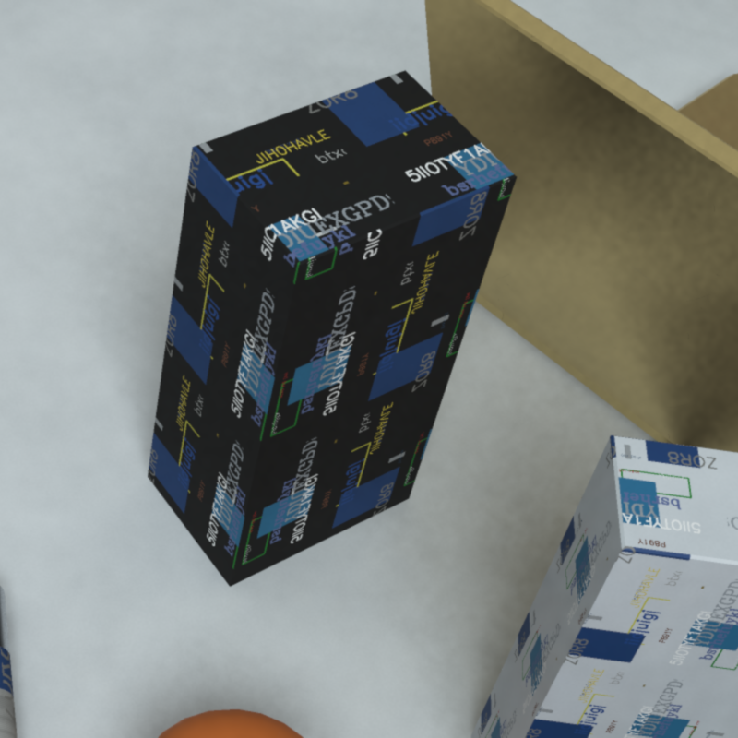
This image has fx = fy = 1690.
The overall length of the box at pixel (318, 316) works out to 0.203 m.
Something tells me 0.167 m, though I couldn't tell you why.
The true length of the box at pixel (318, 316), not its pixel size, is 0.203 m.
